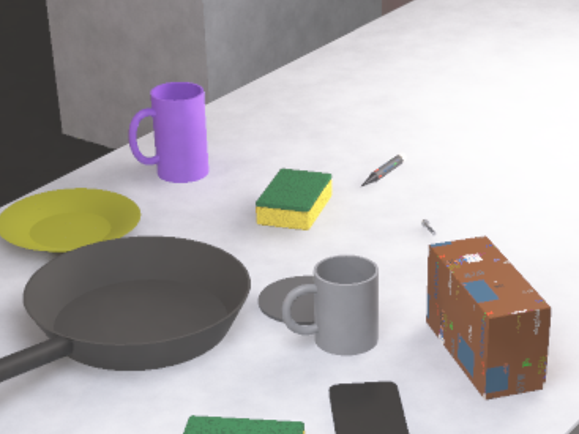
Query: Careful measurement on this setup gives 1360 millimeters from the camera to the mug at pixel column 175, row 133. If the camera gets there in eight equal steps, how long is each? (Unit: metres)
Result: 0.17
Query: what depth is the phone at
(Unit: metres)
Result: 1.03
